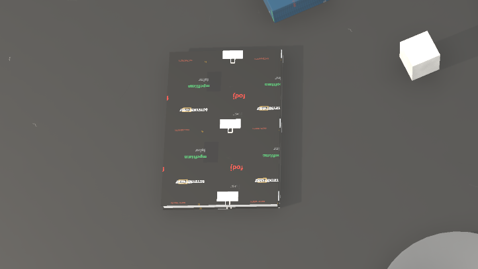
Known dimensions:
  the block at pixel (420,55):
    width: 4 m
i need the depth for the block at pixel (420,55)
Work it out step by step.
4 m can't be right, so I'll go by the picture.
Real size ≈ 4.1 cm
Edges: (403, 62), (436, 48)
Size in pixels = √((436 - 403)² + (62 - 48)²) = 36 px
Focal length ≈ 1140 px
Depth = focal length · real size / size in pixels = 1140 · 4.1 / 36 = 129.8 cm
